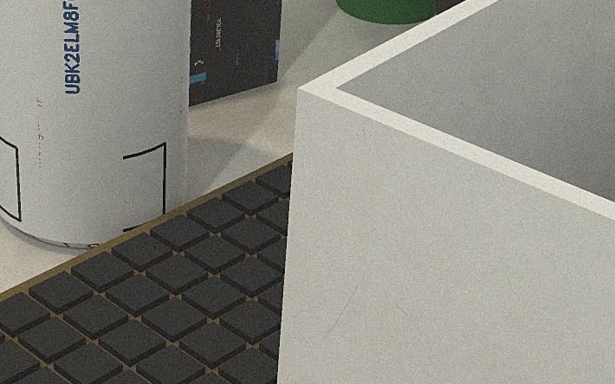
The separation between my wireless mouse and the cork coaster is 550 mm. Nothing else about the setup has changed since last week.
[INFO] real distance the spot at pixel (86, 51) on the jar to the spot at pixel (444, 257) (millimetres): 235
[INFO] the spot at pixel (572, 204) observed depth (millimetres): 251
